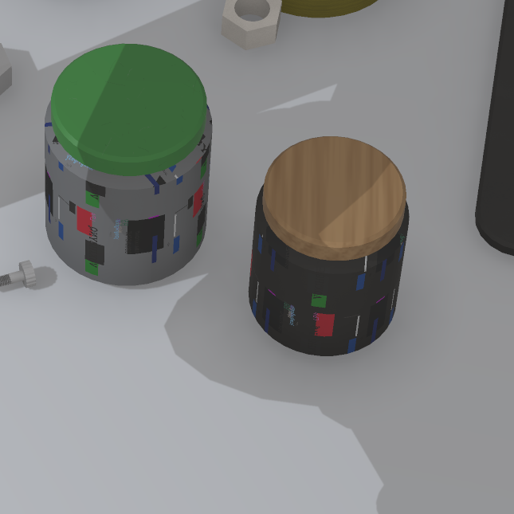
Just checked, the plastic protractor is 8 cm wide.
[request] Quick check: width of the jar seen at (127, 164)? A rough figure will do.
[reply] 9 cm
